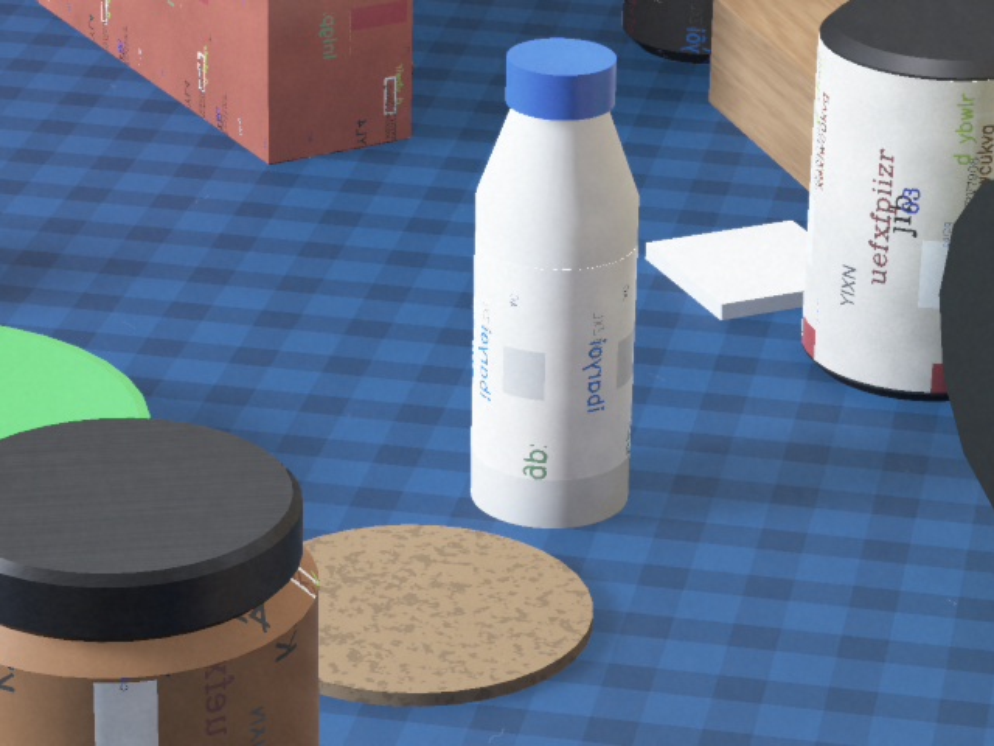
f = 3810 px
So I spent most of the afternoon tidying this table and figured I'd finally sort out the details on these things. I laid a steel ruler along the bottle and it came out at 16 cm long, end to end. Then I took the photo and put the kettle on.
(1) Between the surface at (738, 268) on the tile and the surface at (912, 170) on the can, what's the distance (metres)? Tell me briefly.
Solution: I get 0.143 metres.
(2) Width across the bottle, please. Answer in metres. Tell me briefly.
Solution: 0.052 metres wide.
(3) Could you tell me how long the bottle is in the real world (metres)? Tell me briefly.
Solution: It's 0.16 metres long.
